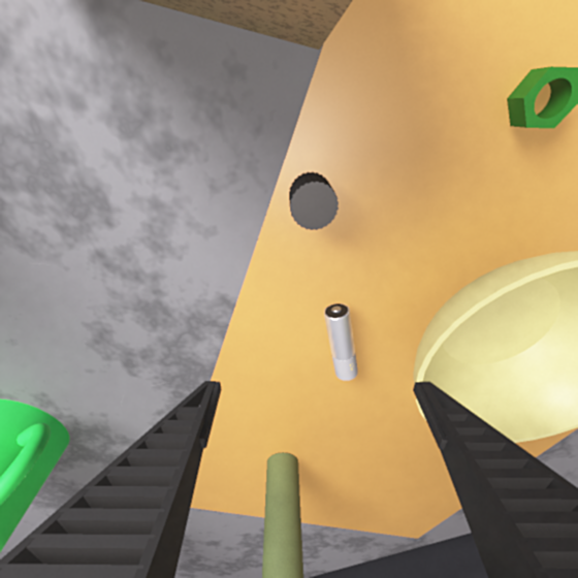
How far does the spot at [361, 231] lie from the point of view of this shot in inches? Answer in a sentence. Seen from the camera, the spot at [361, 231] lies at a depth of 5.8 in.
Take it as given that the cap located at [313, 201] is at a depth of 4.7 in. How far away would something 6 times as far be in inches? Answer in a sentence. That would be 28.2 in.
